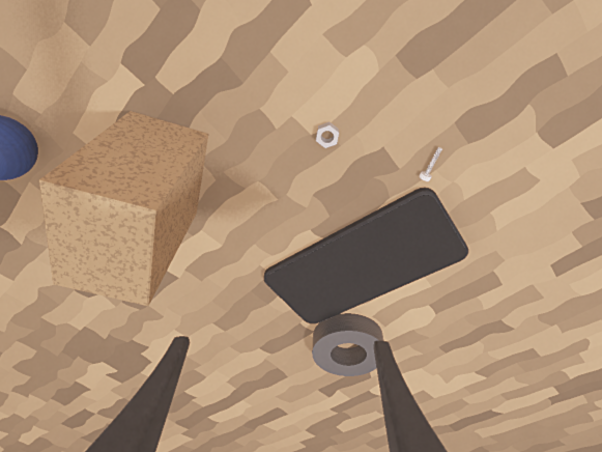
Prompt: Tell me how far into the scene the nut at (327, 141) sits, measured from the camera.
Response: About 234 mm

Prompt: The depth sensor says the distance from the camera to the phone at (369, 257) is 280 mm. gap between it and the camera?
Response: 280 mm

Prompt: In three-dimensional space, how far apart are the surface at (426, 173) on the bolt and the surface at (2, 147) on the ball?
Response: About 255 mm

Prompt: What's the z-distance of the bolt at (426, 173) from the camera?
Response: About 241 mm

